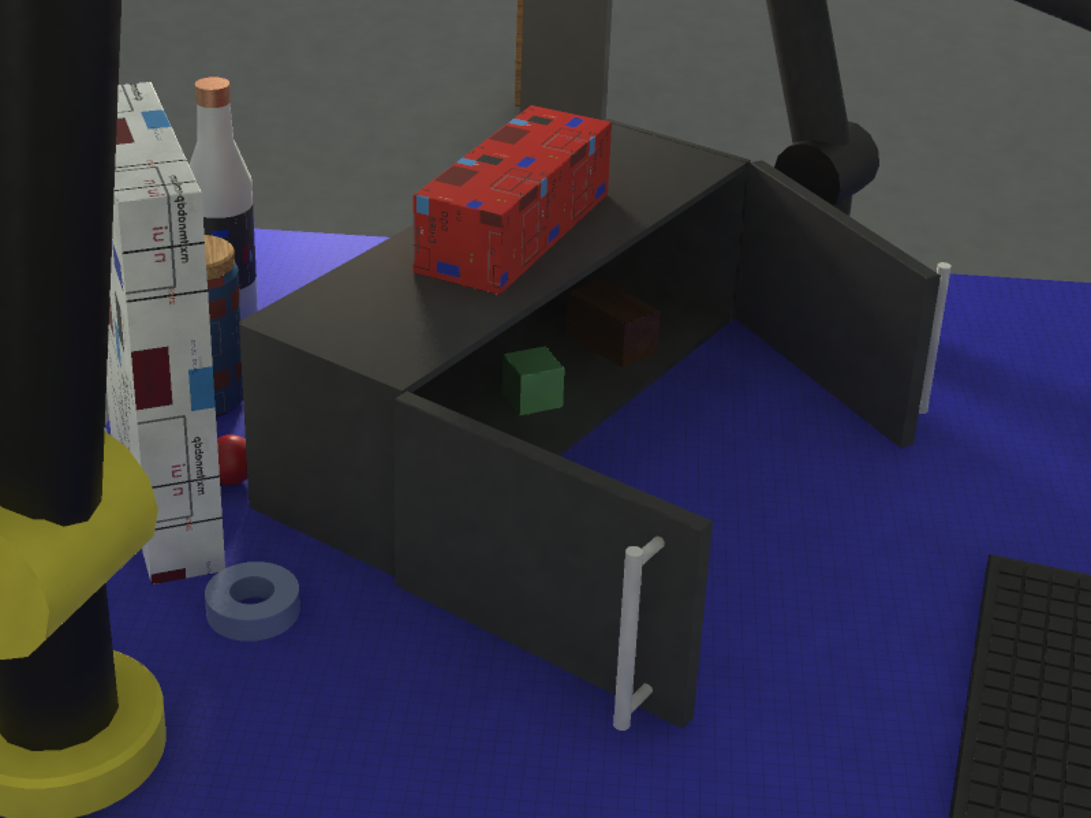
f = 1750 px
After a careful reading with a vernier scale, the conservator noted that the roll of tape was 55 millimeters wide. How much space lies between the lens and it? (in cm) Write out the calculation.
Physical span ≈ 5.5 cm (from the question)
Opposite edges: (206, 603), (298, 599)
Apparent span = sqrt((298 - 206)^2 + (603 - 599)^2) = 92 px
Distance from the camera = focal length * physical span / apparent span = 1750 * 5.5 / 92 = 104.6 cm
